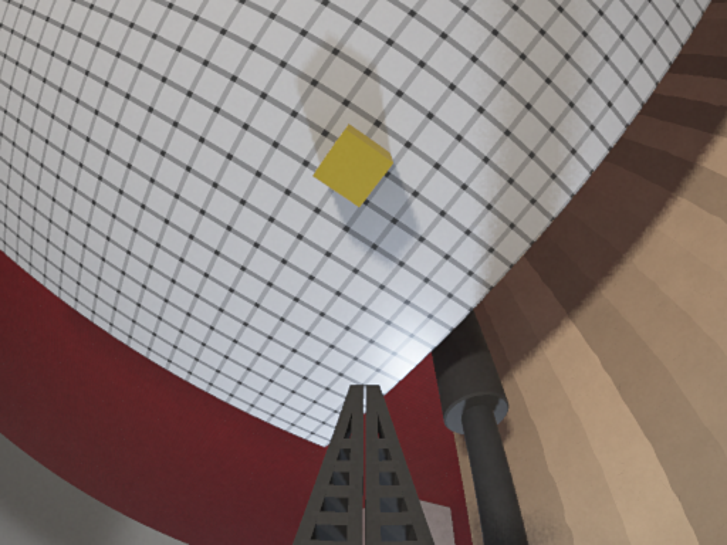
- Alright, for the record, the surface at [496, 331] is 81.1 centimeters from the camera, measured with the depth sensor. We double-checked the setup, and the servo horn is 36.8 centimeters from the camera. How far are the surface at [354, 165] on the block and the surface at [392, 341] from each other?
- It comes to 21.3 centimeters.
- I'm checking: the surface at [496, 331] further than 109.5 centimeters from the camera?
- No
